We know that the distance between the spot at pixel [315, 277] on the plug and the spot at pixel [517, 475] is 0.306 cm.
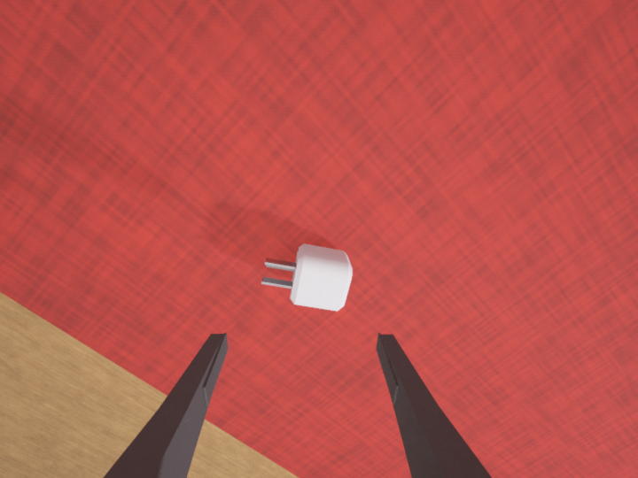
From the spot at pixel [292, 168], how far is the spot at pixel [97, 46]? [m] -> 0.116 meters
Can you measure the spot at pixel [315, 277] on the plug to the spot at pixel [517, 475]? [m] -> It looks closer to 0.306 meters, so I'd double-check that 0.306 cm.
